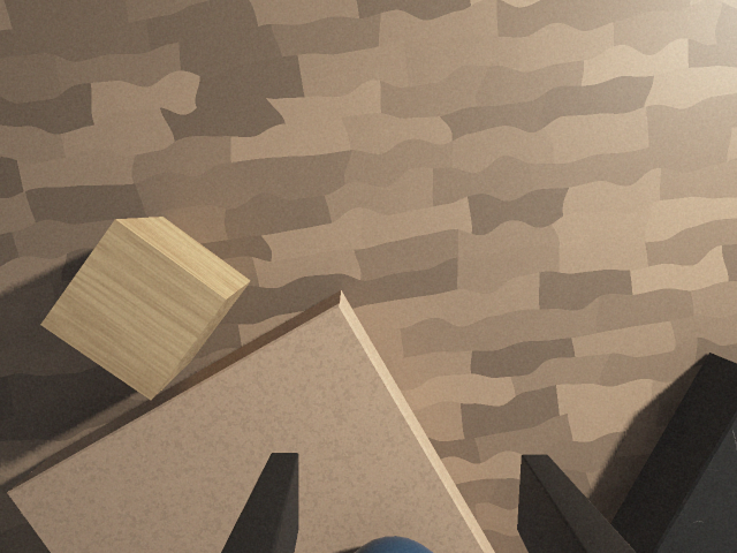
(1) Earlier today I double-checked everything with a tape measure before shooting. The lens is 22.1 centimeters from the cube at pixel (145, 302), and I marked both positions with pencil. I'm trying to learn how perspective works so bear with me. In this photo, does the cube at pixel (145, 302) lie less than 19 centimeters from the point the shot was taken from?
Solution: no
